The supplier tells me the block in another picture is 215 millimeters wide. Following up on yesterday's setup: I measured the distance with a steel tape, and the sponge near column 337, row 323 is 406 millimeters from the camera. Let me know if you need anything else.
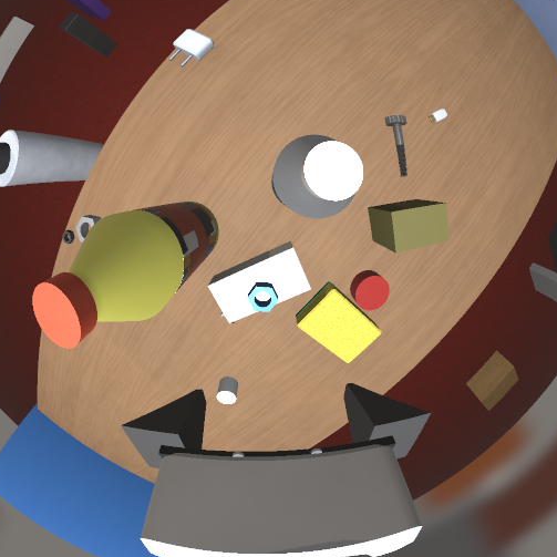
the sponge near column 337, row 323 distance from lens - 406 millimeters
